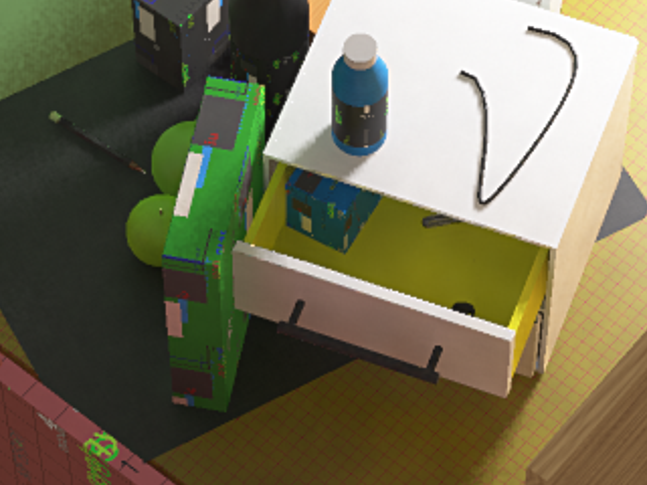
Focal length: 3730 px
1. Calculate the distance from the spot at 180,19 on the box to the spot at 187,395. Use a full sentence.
A string stretched from the spot at 180,19 on the box to the spot at 187,395 would measure 0.37 m.
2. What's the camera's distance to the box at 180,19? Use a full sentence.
Relative to the camera, the box at 180,19 sits at a depth of 3.57 m.
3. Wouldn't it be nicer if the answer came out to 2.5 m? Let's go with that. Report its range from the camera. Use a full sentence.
The depth of the box at 180,19 is 3.57 m.
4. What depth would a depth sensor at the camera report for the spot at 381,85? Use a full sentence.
The camera sees the spot at 381,85 at a depth of 3.27 m.
